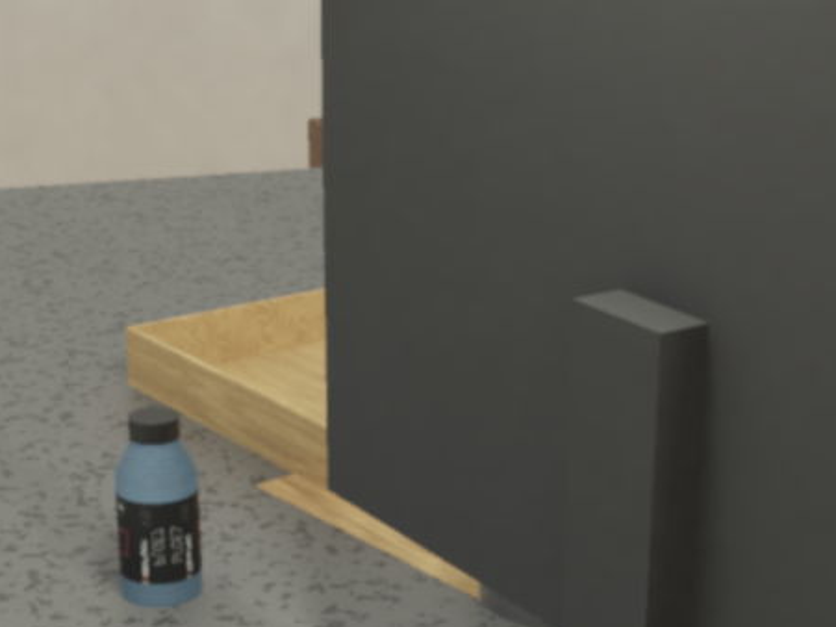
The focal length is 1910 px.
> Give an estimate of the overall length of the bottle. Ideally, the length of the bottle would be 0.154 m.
My estimate is 0.118 m.
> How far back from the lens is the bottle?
Depth: 1.114 m.
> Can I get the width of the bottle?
0.047 m, roughly.
